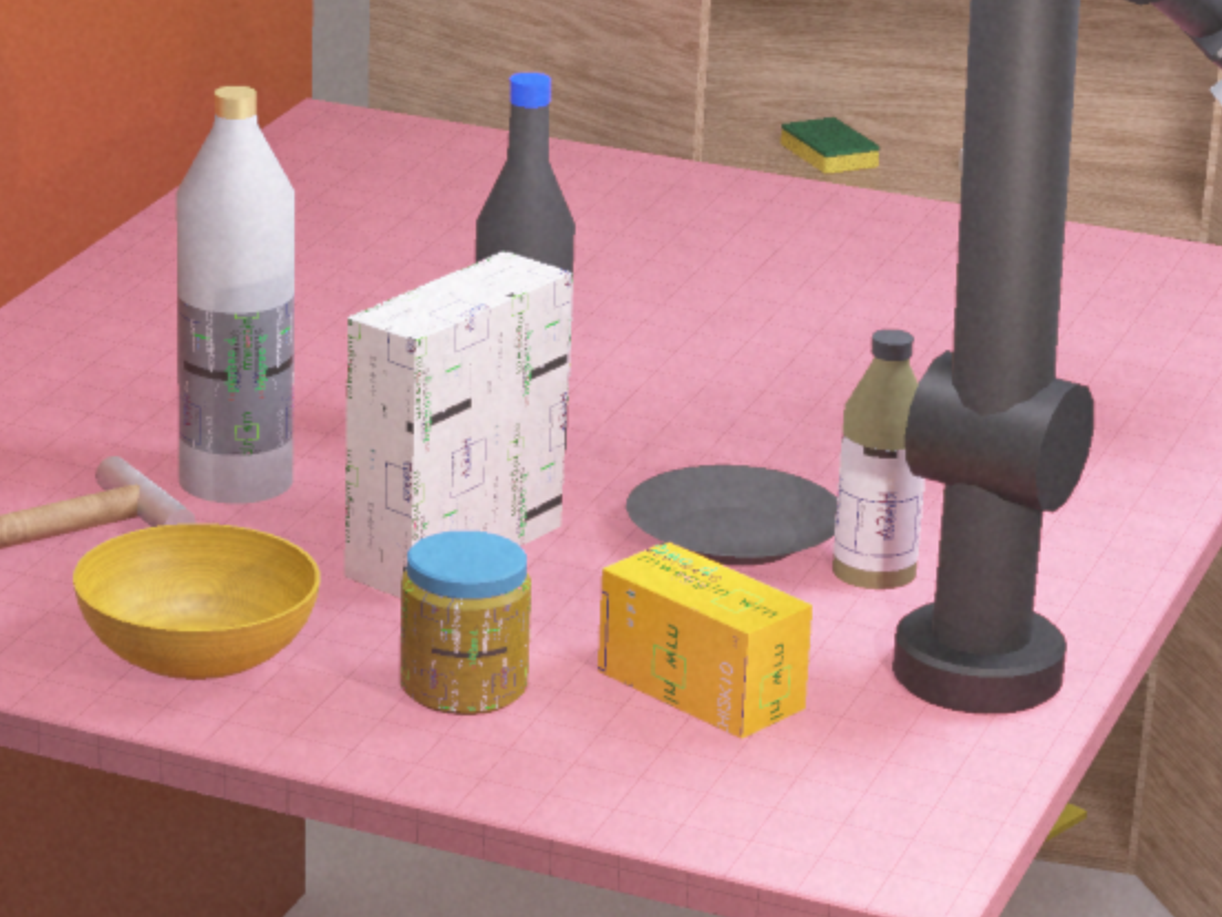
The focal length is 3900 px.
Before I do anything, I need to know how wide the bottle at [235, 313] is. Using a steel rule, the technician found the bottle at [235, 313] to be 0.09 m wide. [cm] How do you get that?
Actual span: about 9.0 cm, as given
So the width is 9.0 cm.
